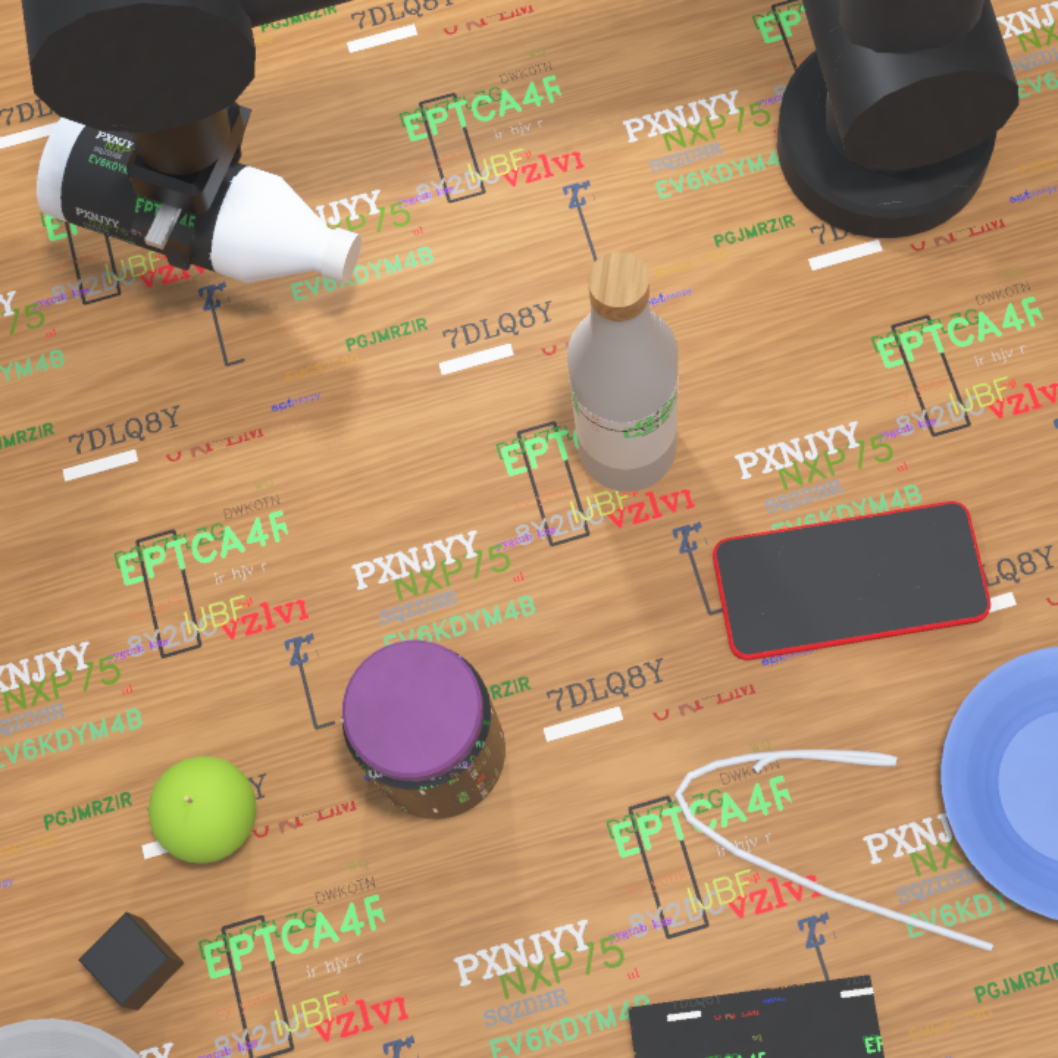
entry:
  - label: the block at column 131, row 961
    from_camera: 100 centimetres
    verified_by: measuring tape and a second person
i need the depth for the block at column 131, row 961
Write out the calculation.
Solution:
Distance from the camera = 100.0 cm (given)
Answer: 100.0 cm
